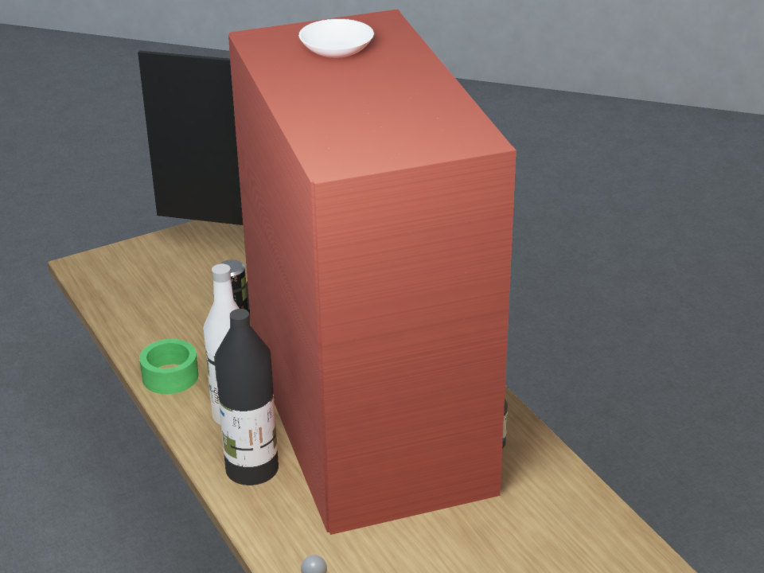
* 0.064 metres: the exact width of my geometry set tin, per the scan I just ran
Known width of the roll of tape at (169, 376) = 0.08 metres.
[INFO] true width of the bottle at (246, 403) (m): 0.07
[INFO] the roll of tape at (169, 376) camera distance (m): 2.01
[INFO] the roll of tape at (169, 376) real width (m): 0.08
